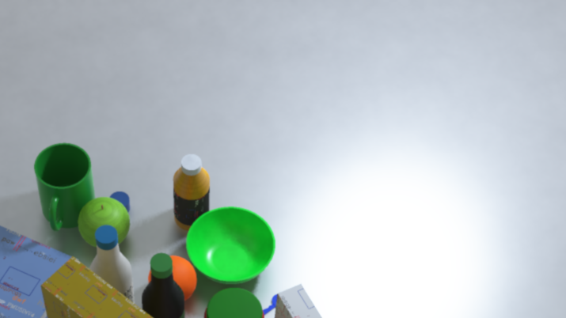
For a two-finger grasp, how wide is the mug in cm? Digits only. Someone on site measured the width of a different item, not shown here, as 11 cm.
8
